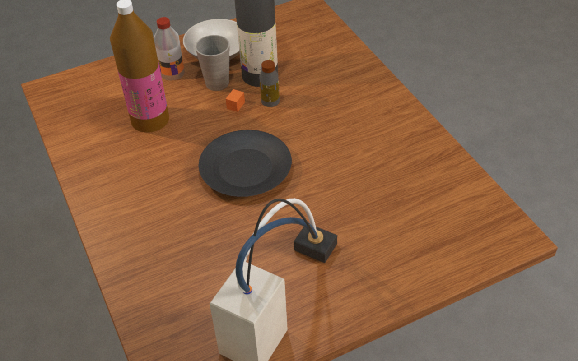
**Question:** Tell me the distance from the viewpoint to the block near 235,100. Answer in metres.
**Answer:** 1.69m

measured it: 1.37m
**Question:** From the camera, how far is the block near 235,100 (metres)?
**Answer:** 1.37m

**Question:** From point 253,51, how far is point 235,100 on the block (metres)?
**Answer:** 0.1m

